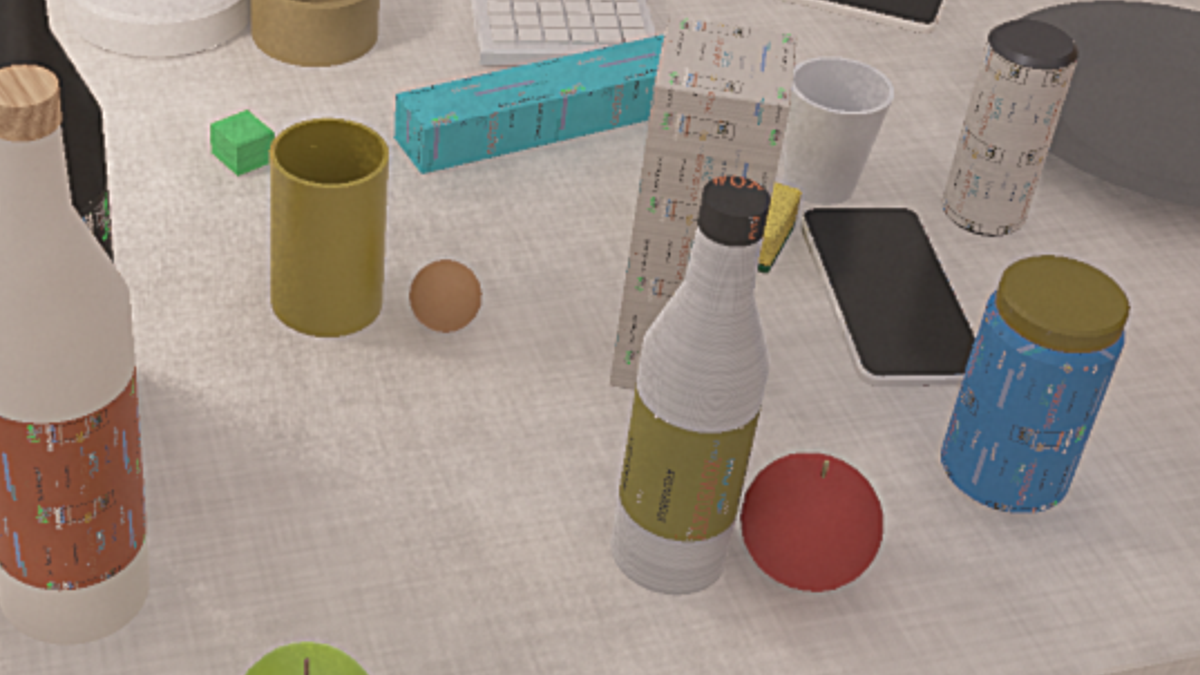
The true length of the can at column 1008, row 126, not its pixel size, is 0.138 m.
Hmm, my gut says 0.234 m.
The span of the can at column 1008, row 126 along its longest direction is 0.138 m.
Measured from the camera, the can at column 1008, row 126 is 1.106 m away.
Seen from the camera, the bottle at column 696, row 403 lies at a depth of 0.841 m.
